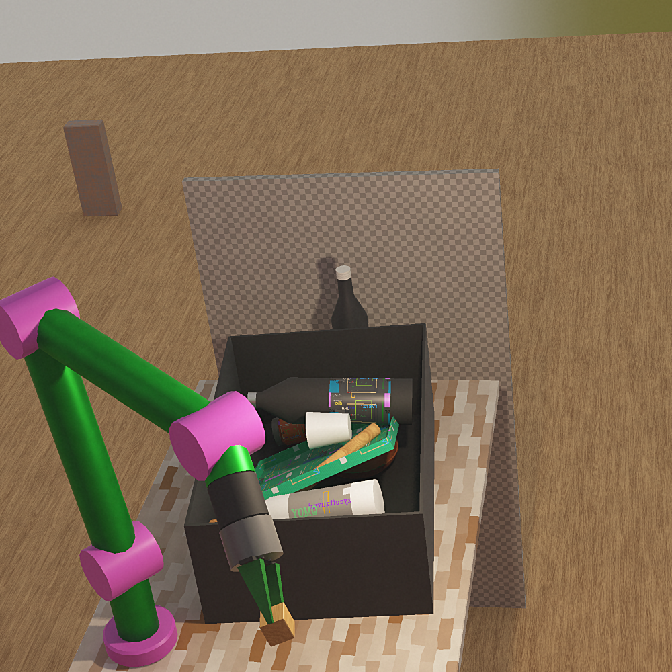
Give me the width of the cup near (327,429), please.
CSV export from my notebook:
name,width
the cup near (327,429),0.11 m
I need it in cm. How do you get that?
Real span ≈ 11.0 cm (from the question)
There's nothing to calculate: the width is 11.0 cm.
